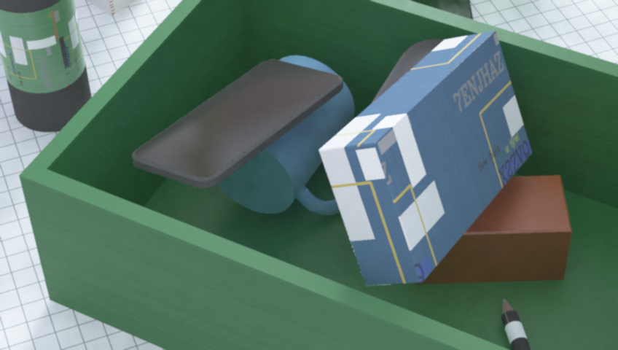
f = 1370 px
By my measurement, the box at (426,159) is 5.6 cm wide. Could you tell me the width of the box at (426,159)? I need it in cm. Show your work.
Real span ≈ 5.6 cm (as stated)
There's nothing to calculate: the width is 5.6 cm.
